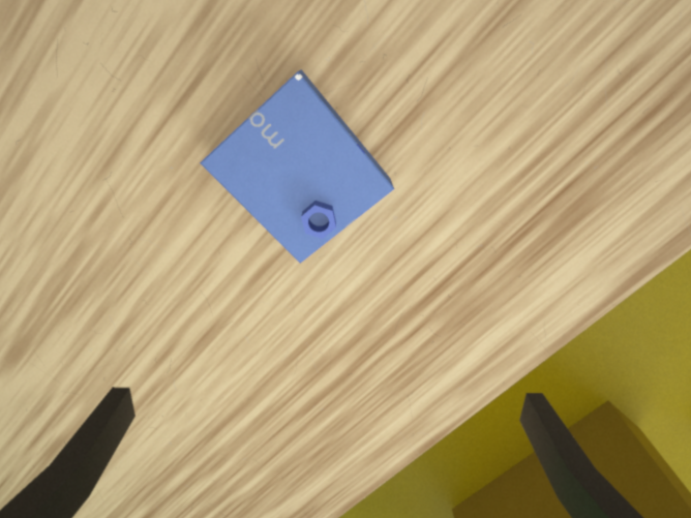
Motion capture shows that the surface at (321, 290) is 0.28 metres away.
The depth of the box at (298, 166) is 0.22 metres.
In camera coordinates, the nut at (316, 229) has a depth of 0.23 metres.
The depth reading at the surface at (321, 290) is 0.28 metres.
